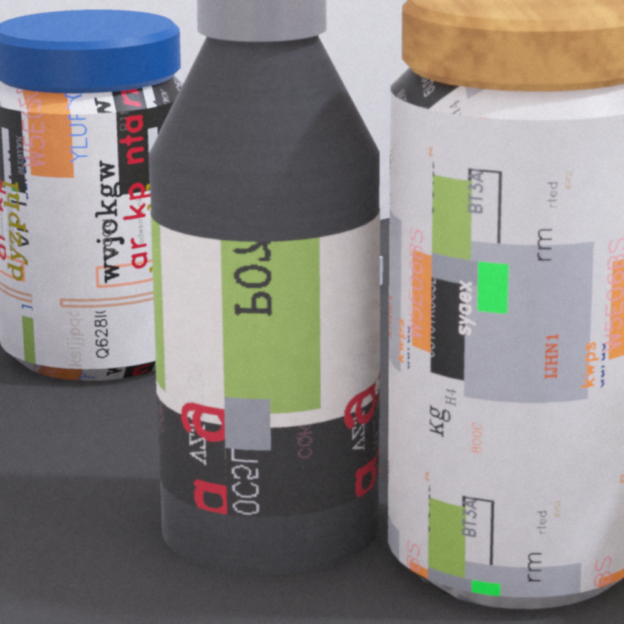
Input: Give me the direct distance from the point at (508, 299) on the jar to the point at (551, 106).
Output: 0.043 m
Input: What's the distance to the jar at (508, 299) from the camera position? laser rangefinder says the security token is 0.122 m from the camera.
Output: 0.42 m
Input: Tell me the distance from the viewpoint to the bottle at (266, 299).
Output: 0.445 m
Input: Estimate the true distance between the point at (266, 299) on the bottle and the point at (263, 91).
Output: 0.047 m
